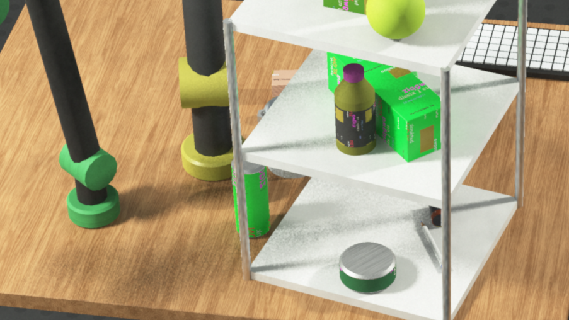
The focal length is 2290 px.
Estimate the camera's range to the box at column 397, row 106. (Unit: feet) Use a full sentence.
Measured from the camera, the box at column 397, row 106 is 10.7 feet away.
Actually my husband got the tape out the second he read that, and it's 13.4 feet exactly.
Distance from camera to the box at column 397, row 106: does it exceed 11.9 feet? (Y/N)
Y
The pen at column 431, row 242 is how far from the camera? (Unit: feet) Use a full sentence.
The pen at column 431, row 242 has a depth from the camera of 14.3 feet.
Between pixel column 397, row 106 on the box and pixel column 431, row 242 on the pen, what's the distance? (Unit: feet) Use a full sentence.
In the real scene, pixel column 397, row 106 on the box and pixel column 431, row 242 on the pen are separated by 1.2 feet, point to point.
